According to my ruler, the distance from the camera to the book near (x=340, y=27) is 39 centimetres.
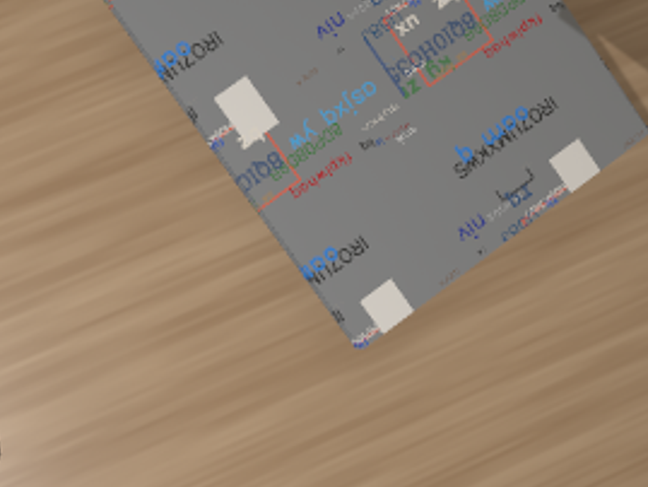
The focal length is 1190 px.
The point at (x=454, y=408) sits 39.6 centimetres from the camera.
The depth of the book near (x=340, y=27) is 39 centimetres.
